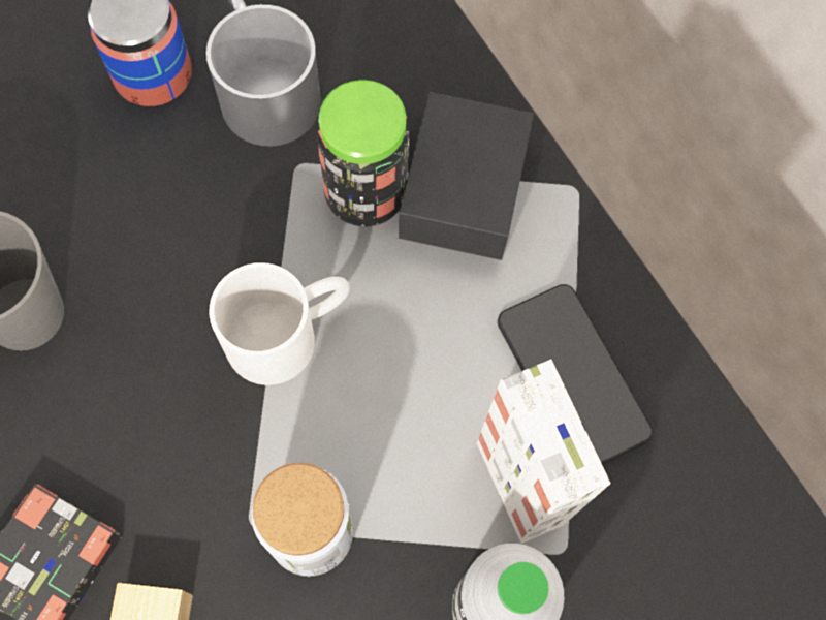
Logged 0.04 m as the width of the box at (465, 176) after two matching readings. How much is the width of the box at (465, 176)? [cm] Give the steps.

Physical size = 4.0 cm, as given
So the width is 4.0 cm.
